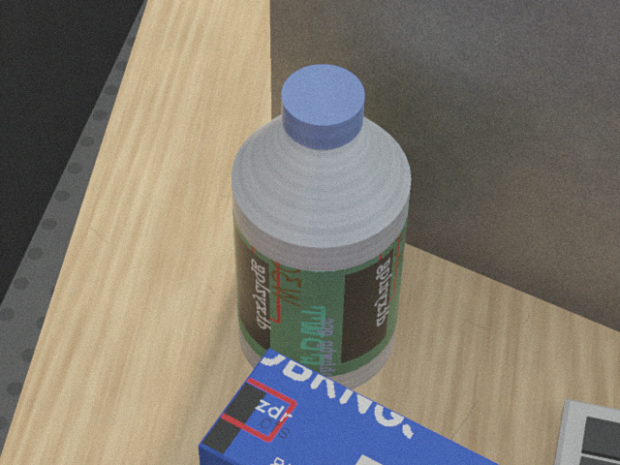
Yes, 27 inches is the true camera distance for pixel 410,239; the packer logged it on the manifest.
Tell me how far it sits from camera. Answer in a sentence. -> You said it's 27 inches.
